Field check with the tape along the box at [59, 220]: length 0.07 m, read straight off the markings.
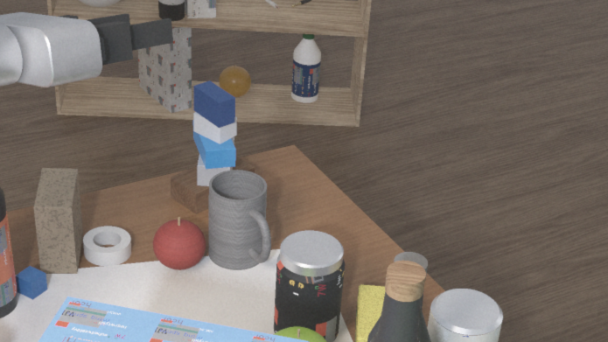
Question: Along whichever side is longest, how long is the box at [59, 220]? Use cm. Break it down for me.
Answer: Actual span = 7.0 cm (given)
There's nothing to calculate: the length is 7.0 cm.
